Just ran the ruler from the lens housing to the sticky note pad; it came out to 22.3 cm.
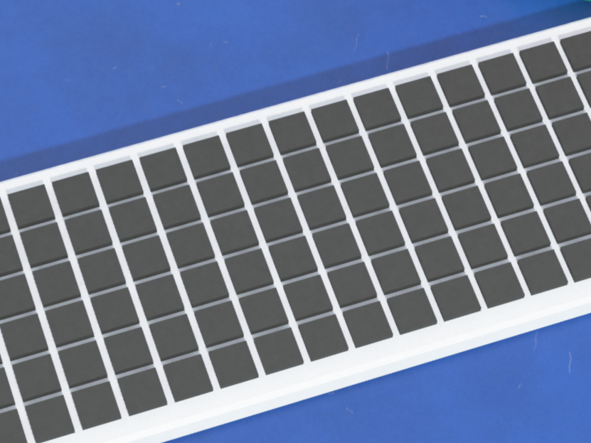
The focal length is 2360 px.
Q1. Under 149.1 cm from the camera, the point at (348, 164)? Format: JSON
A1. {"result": true}

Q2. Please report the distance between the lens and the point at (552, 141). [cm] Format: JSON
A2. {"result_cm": 99.4}

